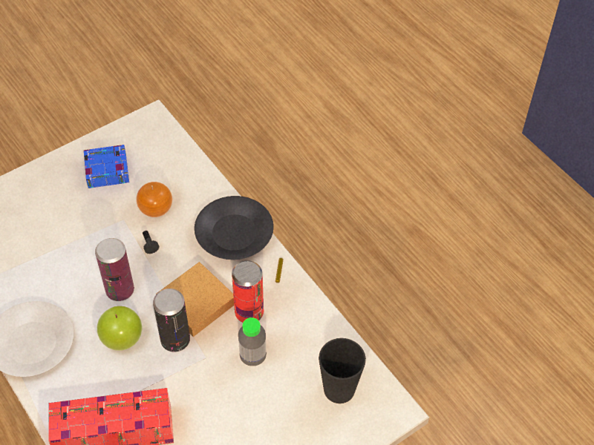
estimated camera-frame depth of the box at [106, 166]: 2 m
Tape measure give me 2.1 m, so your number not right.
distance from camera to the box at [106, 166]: 2.1 m
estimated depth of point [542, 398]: 2.6 m
